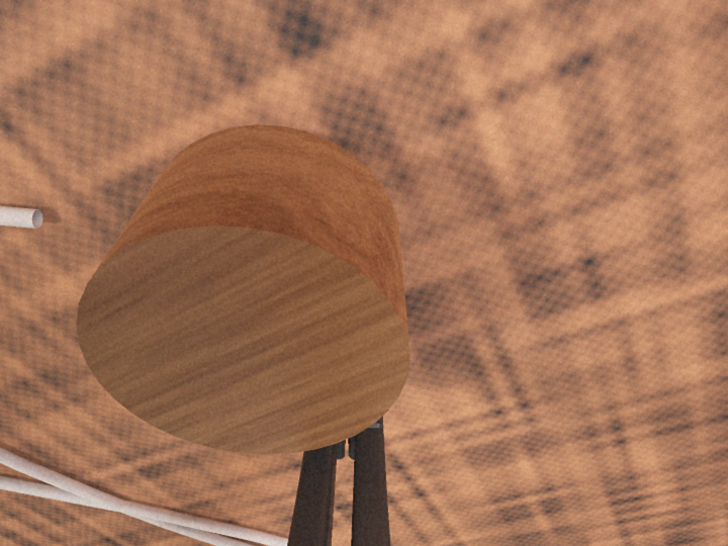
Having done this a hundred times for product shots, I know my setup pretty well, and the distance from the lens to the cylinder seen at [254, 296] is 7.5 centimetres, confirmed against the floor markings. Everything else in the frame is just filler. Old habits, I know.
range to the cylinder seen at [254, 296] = 7.5 centimetres
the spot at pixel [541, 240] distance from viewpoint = 10.9 centimetres
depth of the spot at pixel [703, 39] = 8.4 centimetres
